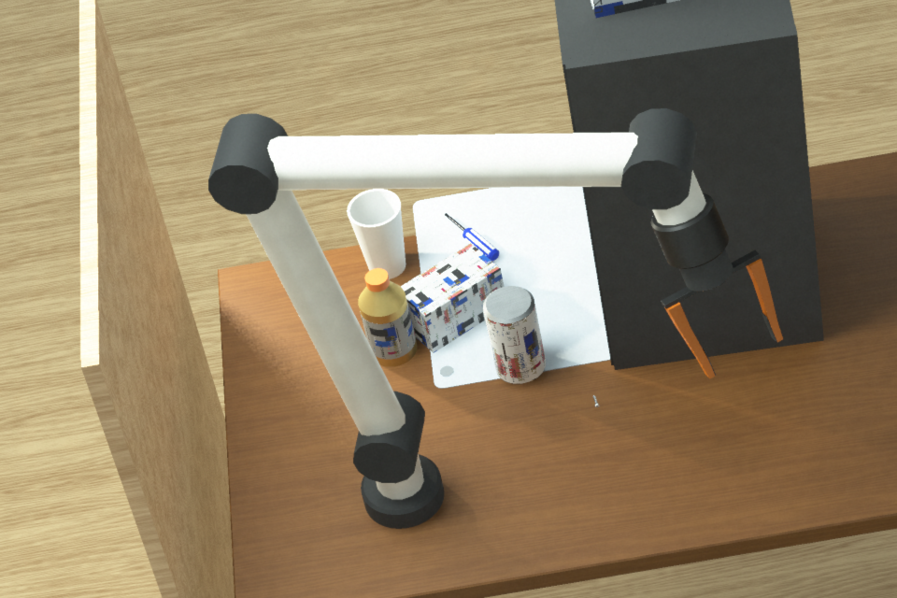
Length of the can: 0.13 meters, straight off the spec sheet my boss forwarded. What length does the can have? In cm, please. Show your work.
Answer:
Actual size ~ 13.0 cm (from the question)
No estimate is needed, so the answer is 13.0 cm.
